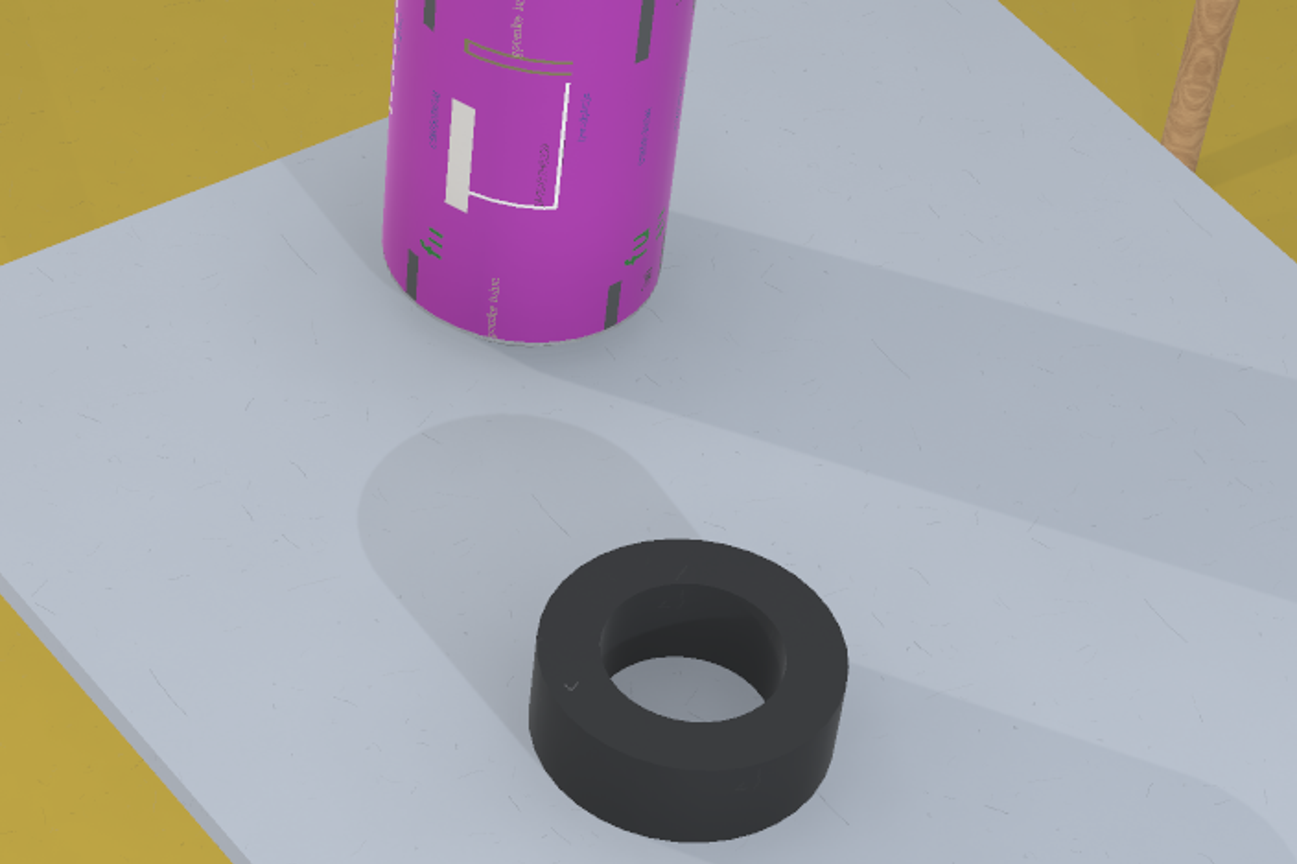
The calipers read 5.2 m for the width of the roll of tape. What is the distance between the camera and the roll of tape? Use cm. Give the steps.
5.2 m can't be right, so I'll go by the picture.
True size ~ 5.2 cm
Opposite edges: (533, 668), (840, 712)
Size in pixels = sqrt((840 - 533)**2 + (712 - 668)**2) = 310 px
Focal length ~ 3930 px
Depth = focal length * true size / size in pixels = 3930 * 5.2 / 310 = 65.9 cm
